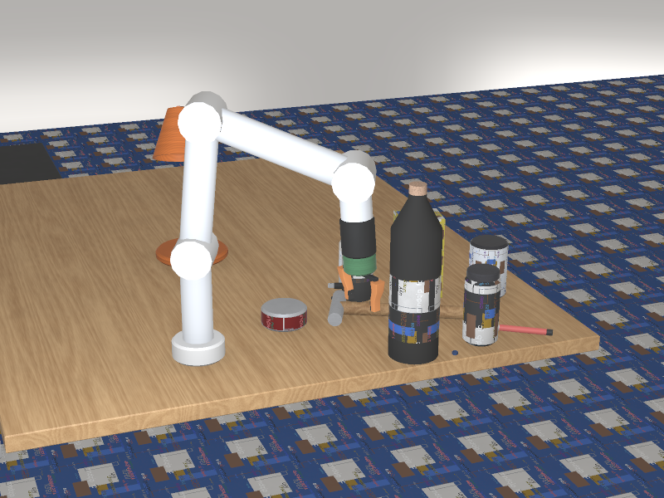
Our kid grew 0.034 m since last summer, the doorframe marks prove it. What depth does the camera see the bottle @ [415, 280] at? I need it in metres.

2.02 m

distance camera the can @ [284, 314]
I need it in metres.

2.18 m

